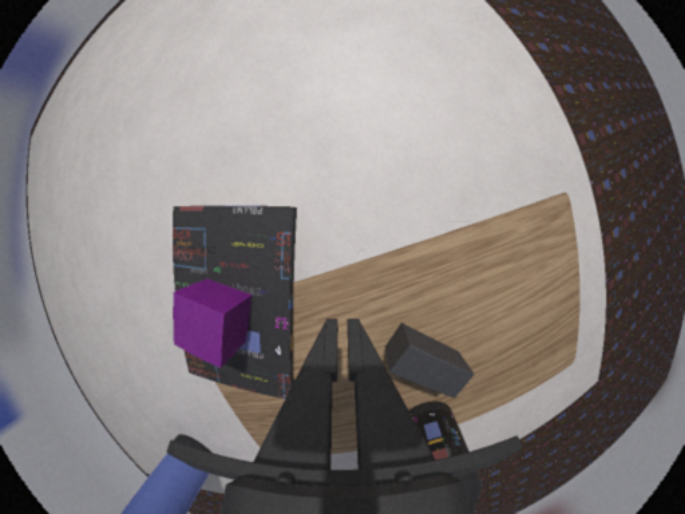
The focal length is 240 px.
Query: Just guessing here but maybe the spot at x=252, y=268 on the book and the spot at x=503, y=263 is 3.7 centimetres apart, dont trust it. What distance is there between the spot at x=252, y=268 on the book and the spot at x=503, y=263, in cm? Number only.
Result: 23.6
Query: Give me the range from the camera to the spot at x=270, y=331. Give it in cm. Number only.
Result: 21.2
